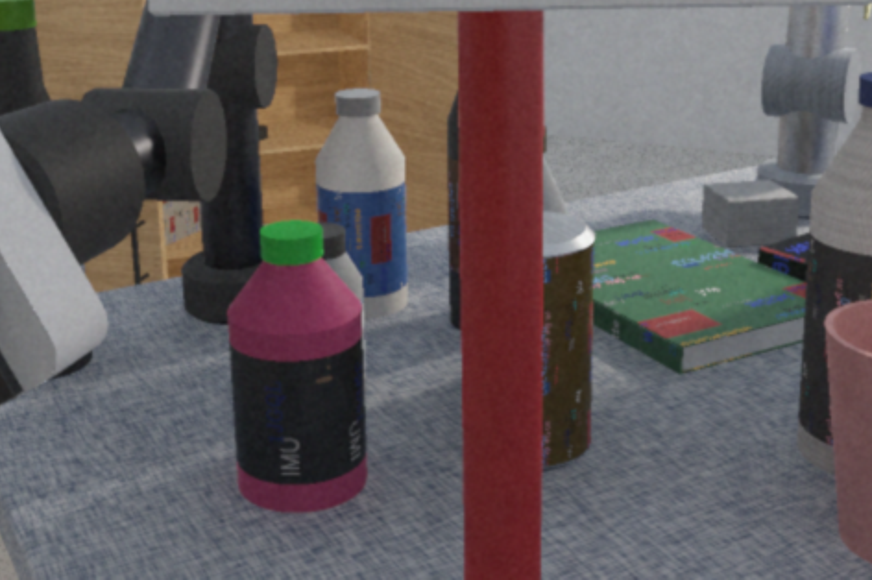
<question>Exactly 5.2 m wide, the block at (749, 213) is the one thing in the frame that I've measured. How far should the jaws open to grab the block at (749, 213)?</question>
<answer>It looks closer to 5.2 centimeters, so I'd double-check that 5.2 m.</answer>
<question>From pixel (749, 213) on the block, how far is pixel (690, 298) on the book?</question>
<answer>About 17 centimeters</answer>
